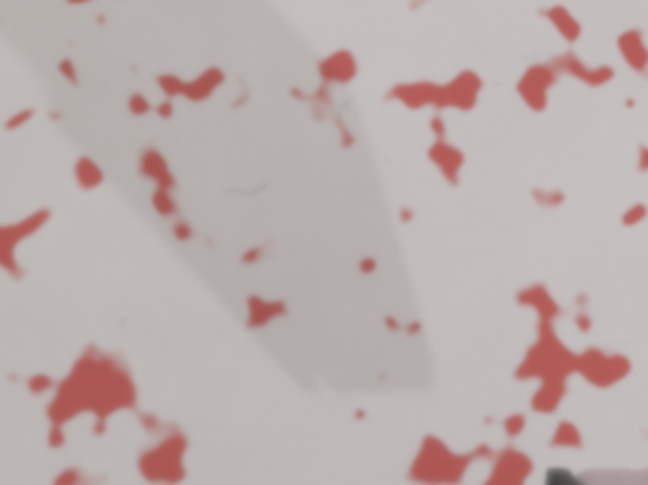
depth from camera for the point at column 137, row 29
Maybe 13.2 cm.
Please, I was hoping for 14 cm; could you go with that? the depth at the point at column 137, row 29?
It's about 13.2 cm away.
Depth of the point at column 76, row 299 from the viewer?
Depth: 12.6 cm.
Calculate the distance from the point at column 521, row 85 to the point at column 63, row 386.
Close to 6.4 cm.
